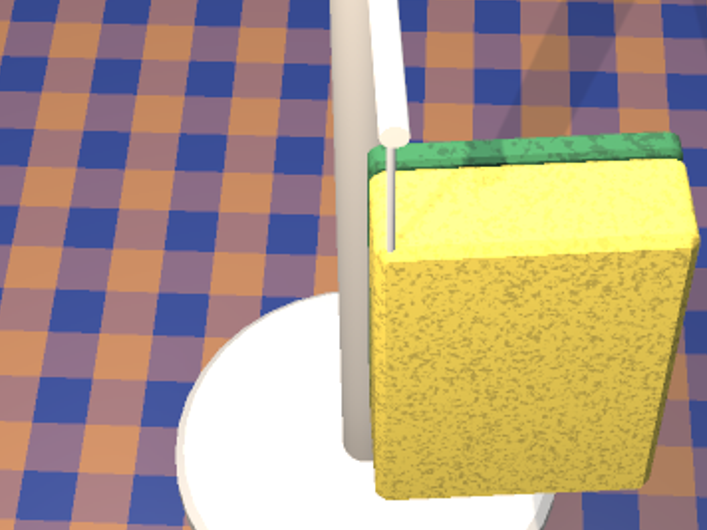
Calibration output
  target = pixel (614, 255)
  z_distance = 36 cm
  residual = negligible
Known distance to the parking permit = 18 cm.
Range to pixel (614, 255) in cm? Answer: 36 cm
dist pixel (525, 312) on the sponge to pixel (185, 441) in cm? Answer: 28 cm
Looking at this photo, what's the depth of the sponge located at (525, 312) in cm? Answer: 37 cm
